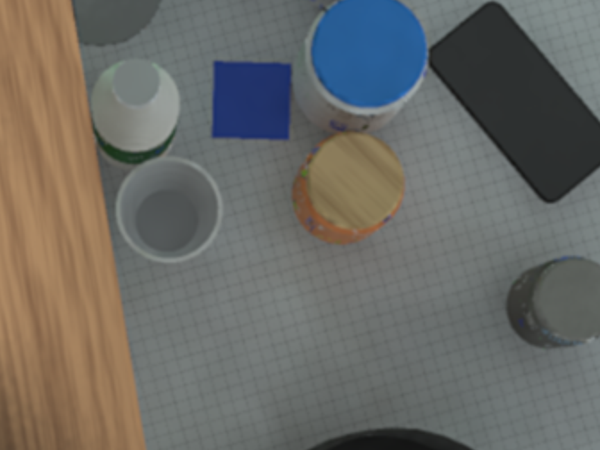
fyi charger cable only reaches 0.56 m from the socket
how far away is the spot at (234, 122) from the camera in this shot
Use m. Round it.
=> About 1.6 m.
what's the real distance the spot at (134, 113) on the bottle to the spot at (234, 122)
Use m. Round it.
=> Close to 0.2 m.
